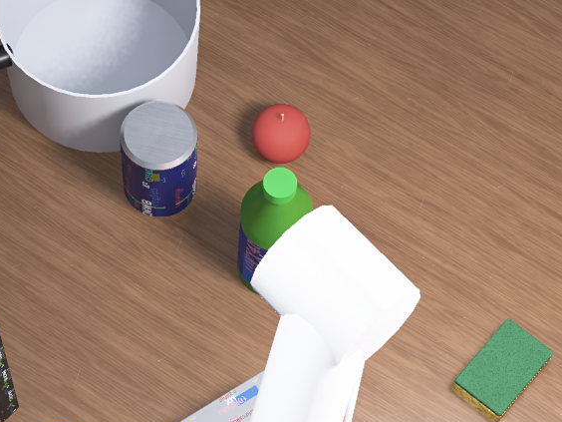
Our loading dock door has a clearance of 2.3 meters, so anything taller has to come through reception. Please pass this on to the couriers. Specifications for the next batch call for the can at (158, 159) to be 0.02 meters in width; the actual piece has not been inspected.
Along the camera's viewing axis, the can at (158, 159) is 1.63 meters out.
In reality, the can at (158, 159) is 0.07 meters wide.
